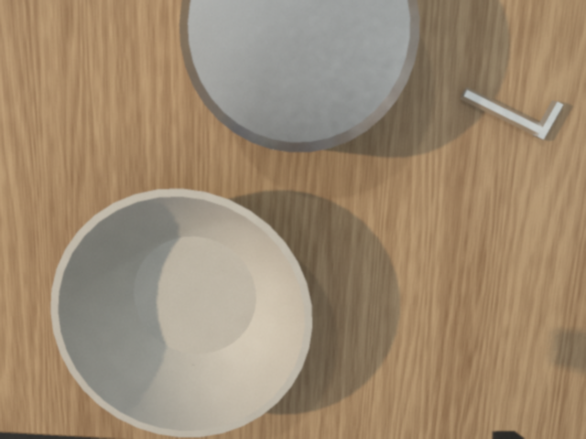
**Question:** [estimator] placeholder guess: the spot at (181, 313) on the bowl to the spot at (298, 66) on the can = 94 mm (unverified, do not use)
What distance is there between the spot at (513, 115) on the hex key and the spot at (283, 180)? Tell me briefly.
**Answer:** Somewhere around 98 mm.

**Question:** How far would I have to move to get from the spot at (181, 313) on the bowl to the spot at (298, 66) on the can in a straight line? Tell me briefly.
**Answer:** About 121 mm apart.

